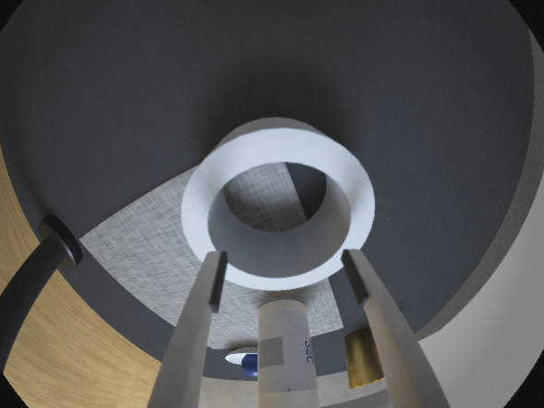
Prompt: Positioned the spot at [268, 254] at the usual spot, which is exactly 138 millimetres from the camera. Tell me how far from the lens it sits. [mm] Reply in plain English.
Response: The depth is 138 millimetres.

